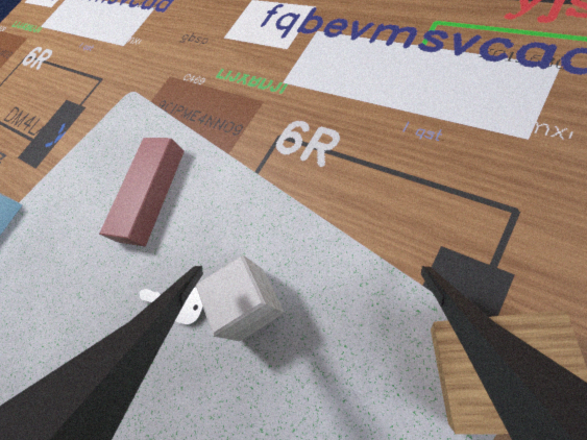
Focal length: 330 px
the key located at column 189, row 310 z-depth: 206 mm.
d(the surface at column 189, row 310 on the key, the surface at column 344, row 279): 98 mm.
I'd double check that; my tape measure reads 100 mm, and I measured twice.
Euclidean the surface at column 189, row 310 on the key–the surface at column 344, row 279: 100 mm.
